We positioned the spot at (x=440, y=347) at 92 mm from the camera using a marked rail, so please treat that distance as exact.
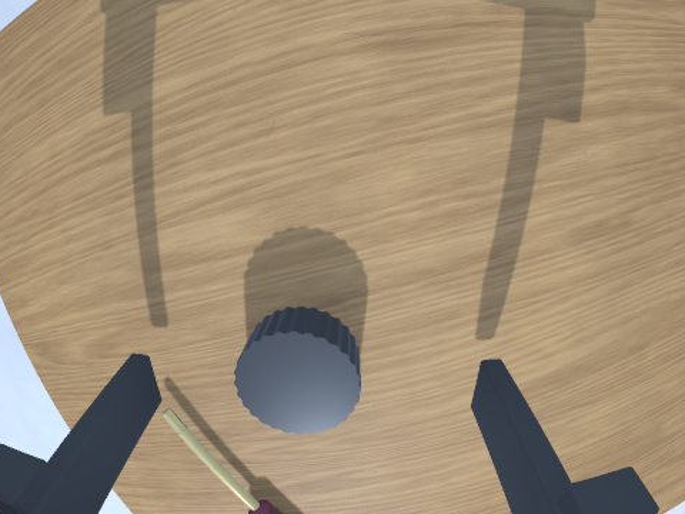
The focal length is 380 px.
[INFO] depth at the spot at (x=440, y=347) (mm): 92
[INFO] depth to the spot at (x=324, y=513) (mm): 112
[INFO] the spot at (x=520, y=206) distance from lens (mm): 82
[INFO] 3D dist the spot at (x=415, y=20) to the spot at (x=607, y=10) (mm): 54
